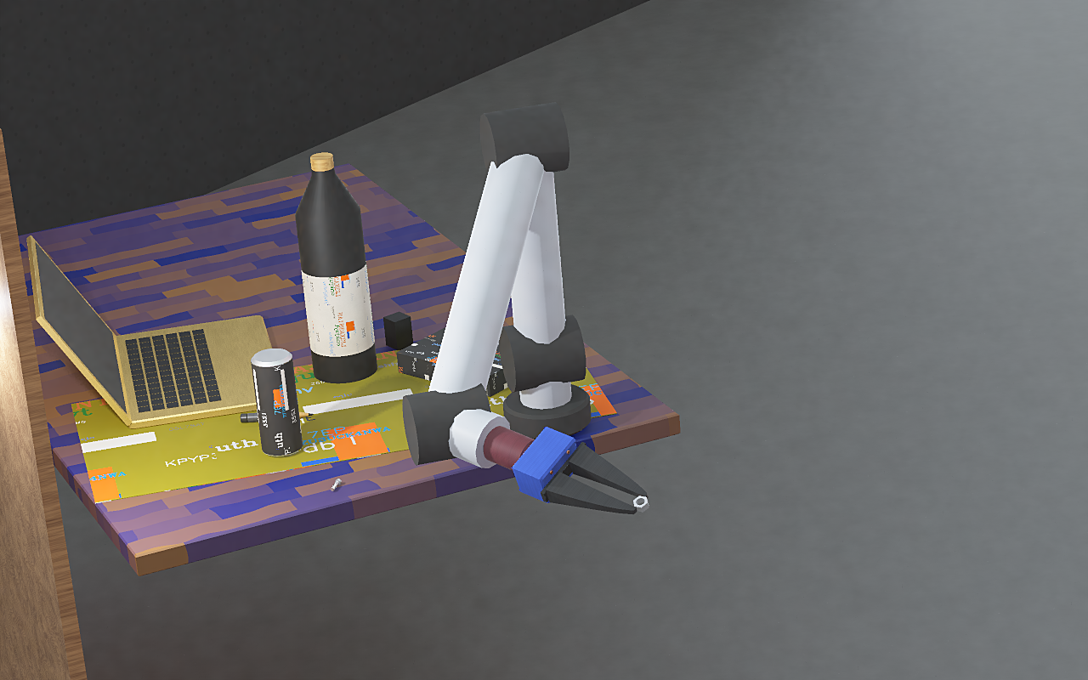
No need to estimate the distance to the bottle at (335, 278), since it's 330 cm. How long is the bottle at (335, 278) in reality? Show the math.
Depth ~ 330.0 cm (given)
Endpoints: (320, 153), (347, 382)
Size in the image = sqrt((347 - 320)**2 + (382 - 153)**2) = 231 px
Focal length ~ 3010 px
Physical size = depth * size in the image / focal length = 330.0 * 231 / 3010 = 25.3 cm
